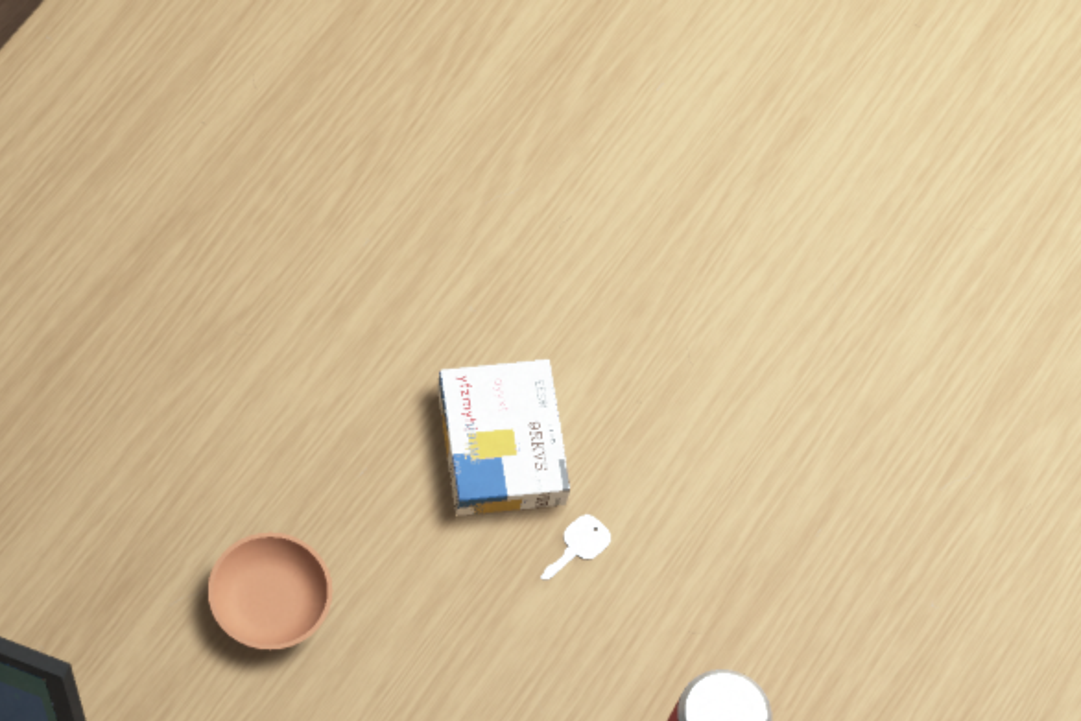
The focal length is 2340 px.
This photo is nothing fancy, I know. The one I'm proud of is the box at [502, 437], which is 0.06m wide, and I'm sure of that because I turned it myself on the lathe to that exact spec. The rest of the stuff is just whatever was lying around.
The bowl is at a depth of 1.23m.
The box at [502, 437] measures 0.06m across.
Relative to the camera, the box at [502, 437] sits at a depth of 1.24m.
